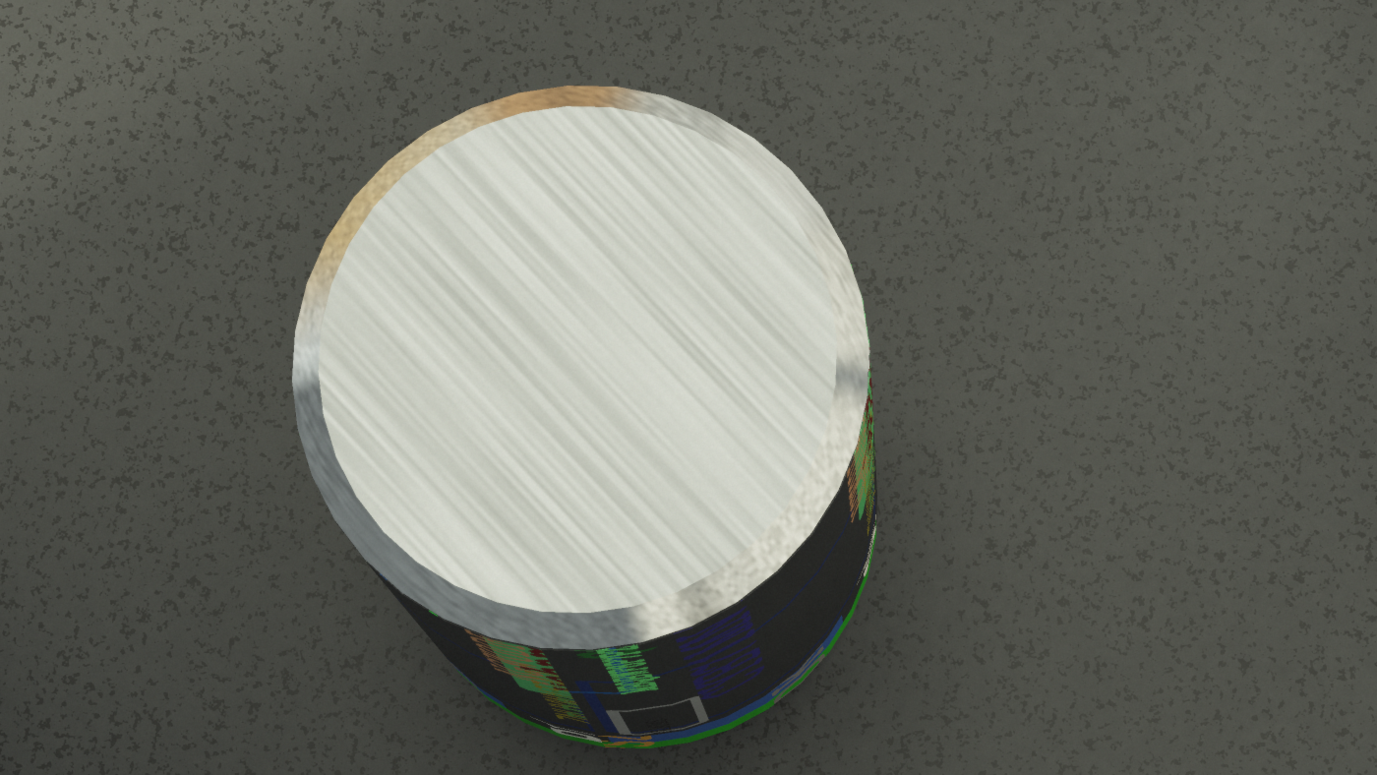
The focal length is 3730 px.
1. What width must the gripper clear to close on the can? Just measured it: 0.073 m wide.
0.073 m
